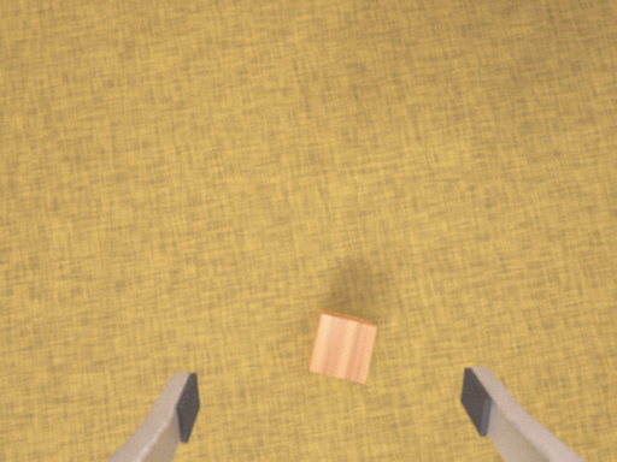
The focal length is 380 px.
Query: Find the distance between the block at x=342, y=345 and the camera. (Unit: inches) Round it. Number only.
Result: 8
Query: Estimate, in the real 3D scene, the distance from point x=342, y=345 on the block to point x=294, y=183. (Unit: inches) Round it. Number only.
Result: 4
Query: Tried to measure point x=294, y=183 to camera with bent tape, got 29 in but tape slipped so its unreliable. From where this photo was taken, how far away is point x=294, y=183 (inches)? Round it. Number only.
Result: 10
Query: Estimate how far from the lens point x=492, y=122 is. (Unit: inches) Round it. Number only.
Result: 10
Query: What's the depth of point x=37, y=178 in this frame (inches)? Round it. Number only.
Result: 10
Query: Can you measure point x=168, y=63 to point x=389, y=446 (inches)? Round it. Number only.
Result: 11
